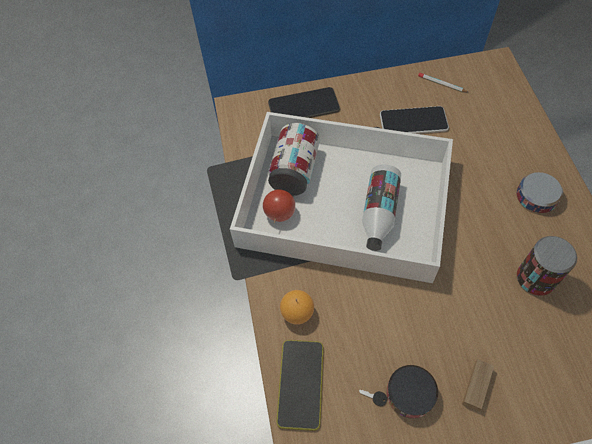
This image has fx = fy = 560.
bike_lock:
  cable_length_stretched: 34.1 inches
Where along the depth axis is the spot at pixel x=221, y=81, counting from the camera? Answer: 58.2 inches
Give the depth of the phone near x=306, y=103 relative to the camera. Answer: 52.2 inches
